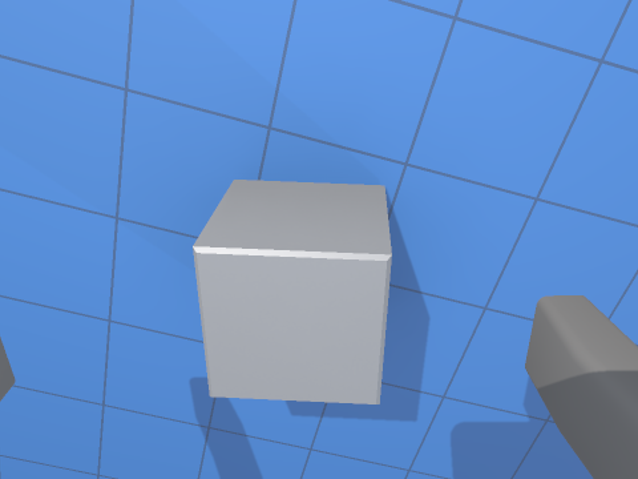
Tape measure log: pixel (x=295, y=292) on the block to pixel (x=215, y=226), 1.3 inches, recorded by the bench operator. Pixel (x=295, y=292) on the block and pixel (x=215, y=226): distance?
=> 1.3 inches
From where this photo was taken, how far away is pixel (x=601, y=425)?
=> around 4.1 inches
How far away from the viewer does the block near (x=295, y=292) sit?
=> around 6.2 inches
